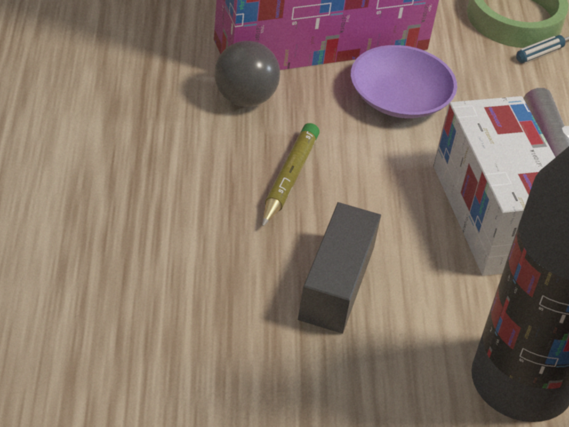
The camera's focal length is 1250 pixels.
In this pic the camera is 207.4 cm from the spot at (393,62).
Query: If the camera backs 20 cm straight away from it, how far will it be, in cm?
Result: 227.4 cm.
